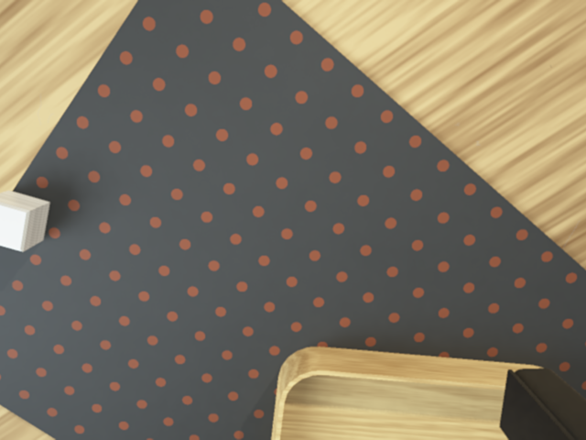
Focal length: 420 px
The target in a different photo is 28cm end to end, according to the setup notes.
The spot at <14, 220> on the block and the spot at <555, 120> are 24.8cm apart.
